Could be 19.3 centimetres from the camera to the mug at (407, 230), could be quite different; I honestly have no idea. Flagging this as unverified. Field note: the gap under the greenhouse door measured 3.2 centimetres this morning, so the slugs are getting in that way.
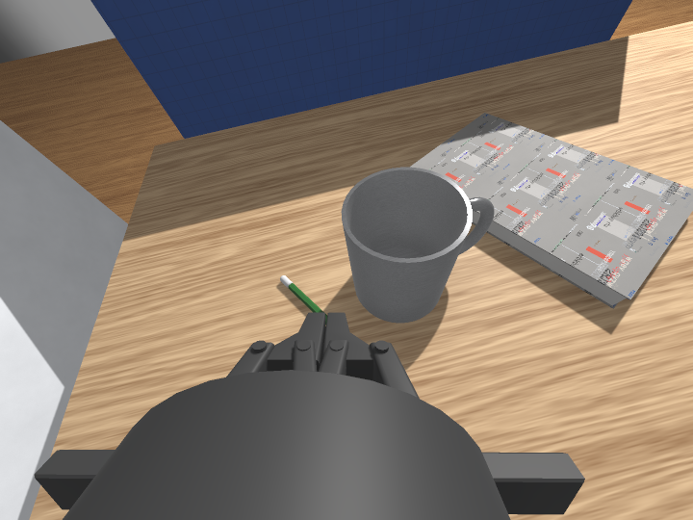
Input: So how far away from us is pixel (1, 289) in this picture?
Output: Around 34.6 centimetres.
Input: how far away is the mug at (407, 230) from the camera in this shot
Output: Around 25.4 centimetres.
